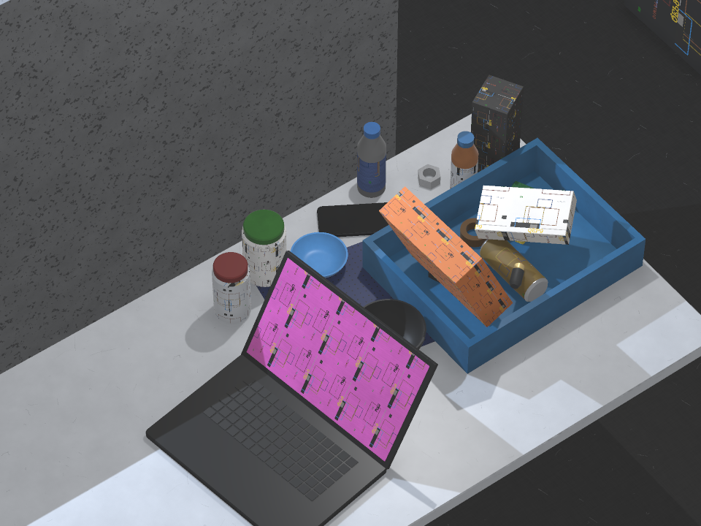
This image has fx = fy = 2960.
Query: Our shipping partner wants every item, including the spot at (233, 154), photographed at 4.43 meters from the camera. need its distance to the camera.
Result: About 5.65 meters.
